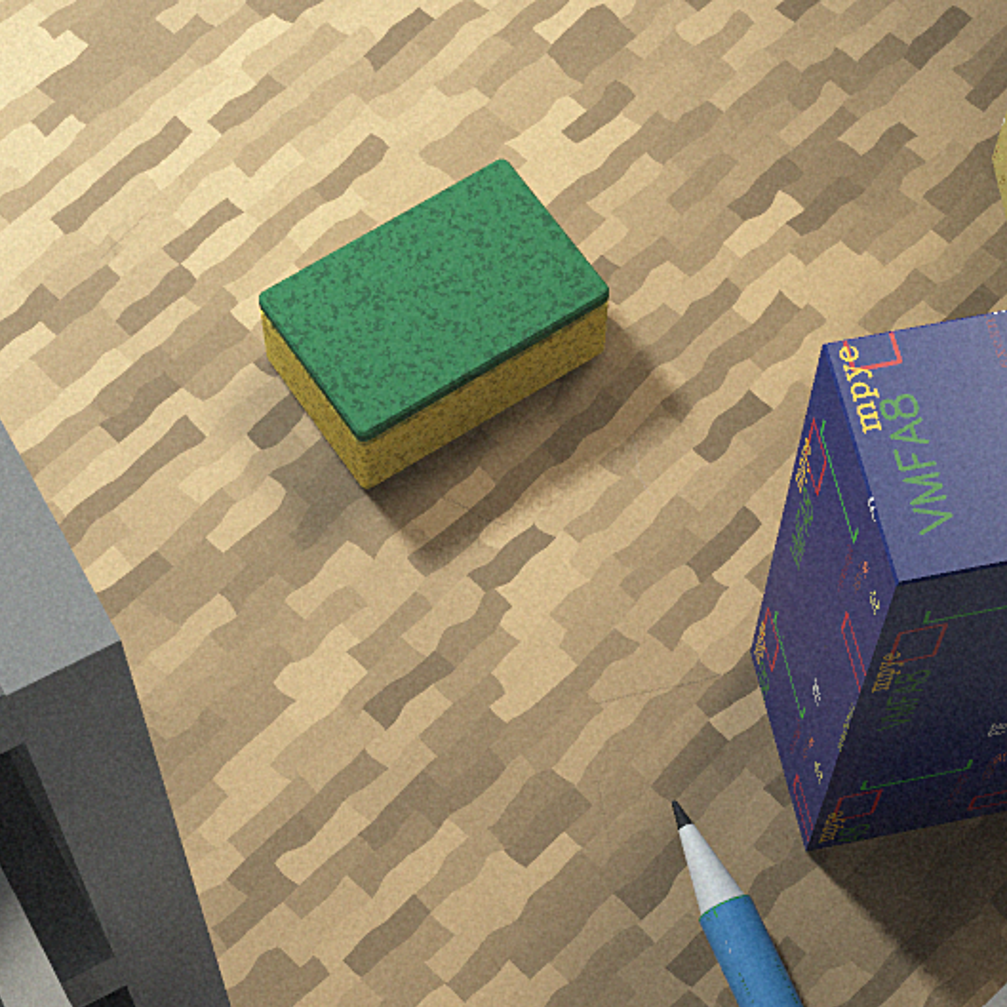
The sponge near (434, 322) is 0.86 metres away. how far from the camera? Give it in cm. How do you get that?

Distance = 86.0 cm, as given
So the depth is 86.0 cm.
